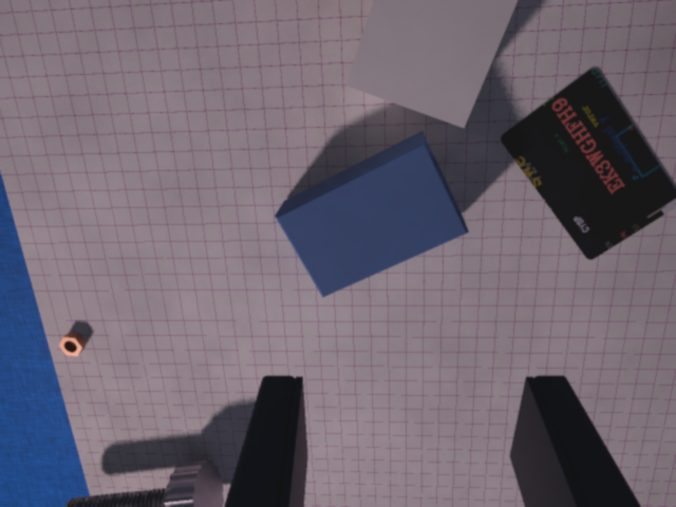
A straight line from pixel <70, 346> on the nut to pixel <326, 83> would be 229 millimetres long.
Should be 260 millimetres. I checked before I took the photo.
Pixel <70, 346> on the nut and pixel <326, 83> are 260 millimetres apart.
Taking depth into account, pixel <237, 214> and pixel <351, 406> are 160 millimetres apart.
